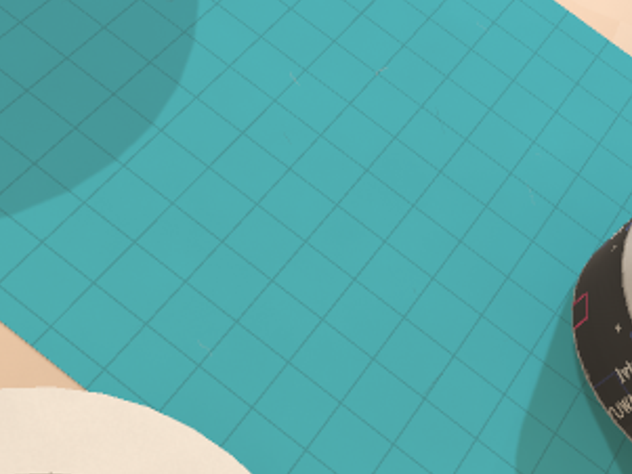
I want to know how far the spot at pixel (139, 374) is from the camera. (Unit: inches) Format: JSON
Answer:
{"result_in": 11}
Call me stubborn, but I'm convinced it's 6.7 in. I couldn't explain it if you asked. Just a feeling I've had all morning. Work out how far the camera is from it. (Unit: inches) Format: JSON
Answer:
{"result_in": 11}
